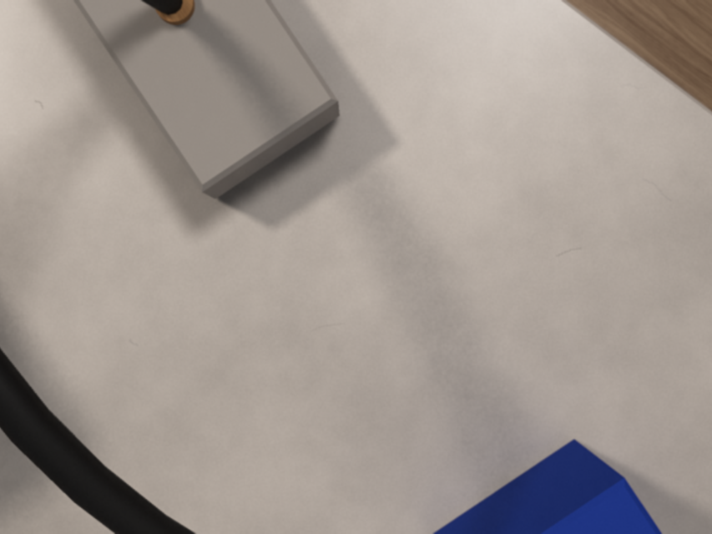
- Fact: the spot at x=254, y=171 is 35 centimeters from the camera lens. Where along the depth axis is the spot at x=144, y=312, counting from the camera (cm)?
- roughly 35.5 cm
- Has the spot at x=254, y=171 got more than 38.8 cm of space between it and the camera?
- no
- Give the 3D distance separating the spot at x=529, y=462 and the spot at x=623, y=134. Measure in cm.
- roughly 12.4 cm
